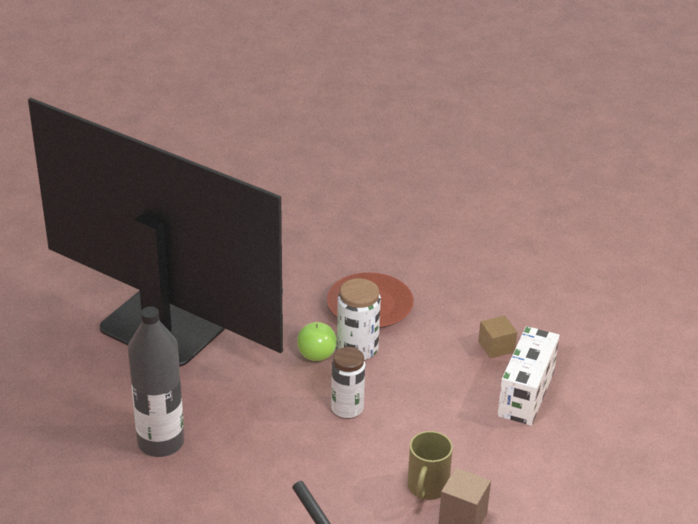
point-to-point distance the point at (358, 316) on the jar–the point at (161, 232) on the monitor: 0.41 m.
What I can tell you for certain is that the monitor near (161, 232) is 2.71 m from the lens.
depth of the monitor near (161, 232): 2.71 m.
